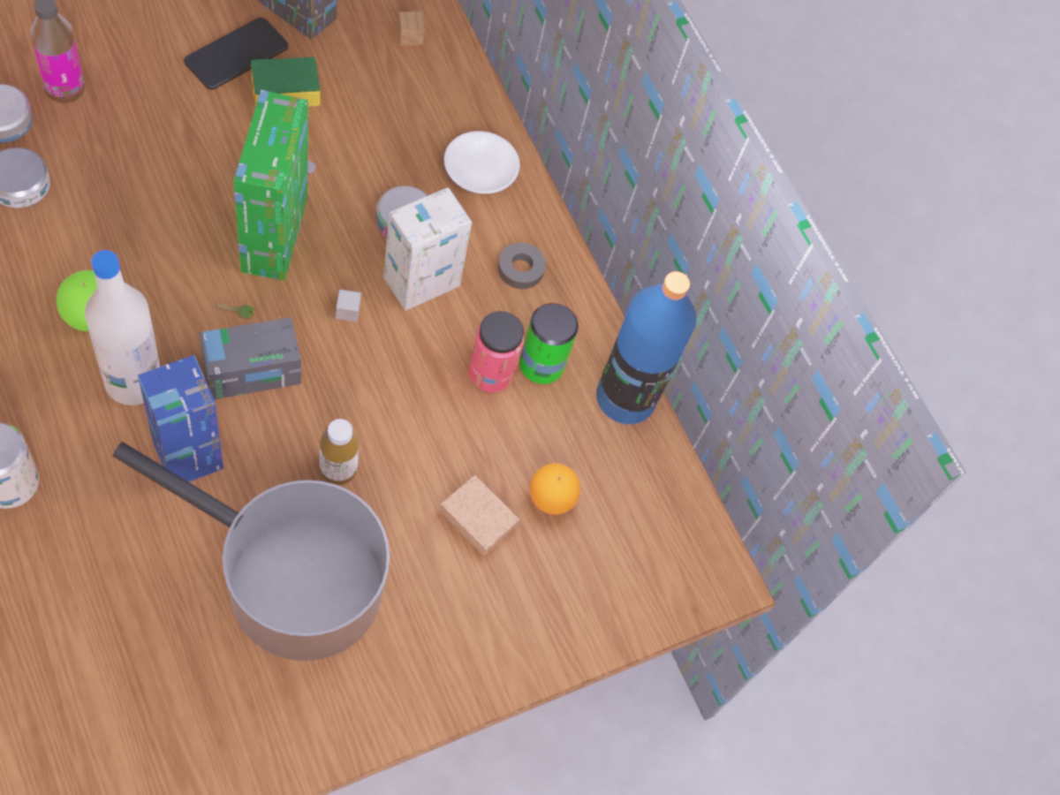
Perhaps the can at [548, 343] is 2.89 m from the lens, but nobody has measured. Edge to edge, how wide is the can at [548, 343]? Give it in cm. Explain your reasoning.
Depth ≈ 189.2 cm
Endpoints: (526, 337), (571, 350)
Apparent size = √((571 − 526)² + (350 − 337)²) = 47 px
Focal length ≈ 1400 px
True size = depth × apparent size ÷ focal length = 189.2 × 47 ÷ 1400 = 6.4 cm
